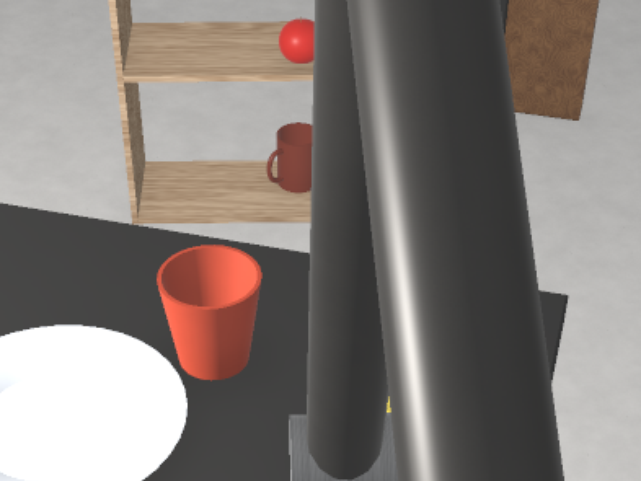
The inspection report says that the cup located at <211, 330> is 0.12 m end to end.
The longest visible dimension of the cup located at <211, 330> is 0.12 m.
